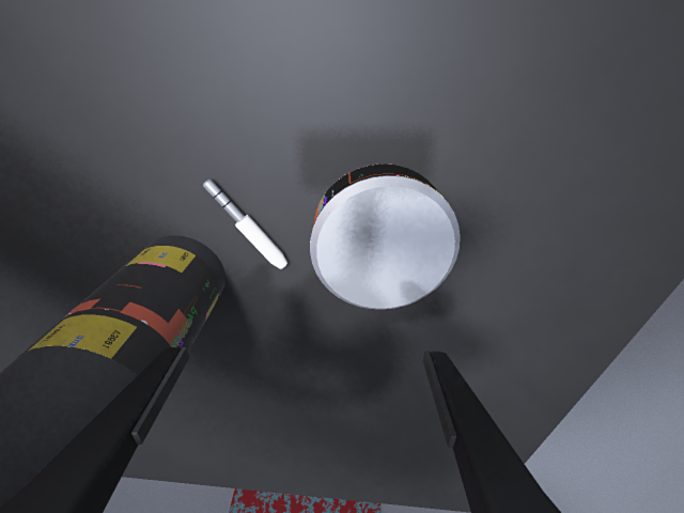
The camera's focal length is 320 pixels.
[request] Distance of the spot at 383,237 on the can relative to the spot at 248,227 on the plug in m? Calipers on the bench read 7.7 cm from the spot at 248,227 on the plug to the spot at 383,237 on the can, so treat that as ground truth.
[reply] 0.077 metres
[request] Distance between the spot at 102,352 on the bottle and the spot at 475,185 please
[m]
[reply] approx. 0.189 metres
